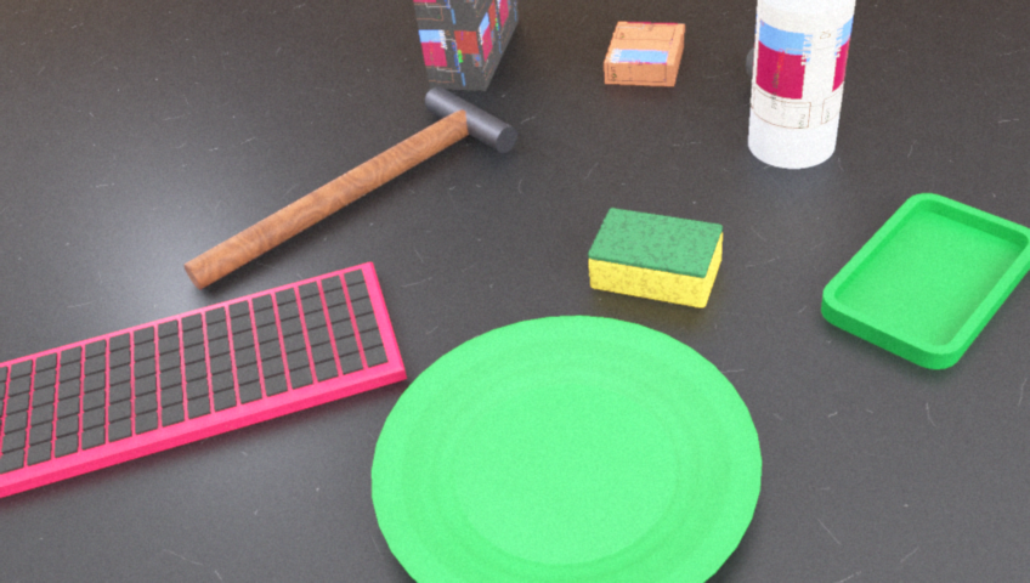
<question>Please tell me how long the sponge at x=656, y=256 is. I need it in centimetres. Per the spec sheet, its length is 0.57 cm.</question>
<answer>It looks closer to 9.7 cm, so I'd double-check that 0.57 cm.</answer>
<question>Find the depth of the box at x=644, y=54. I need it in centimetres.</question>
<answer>~99.9 cm</answer>
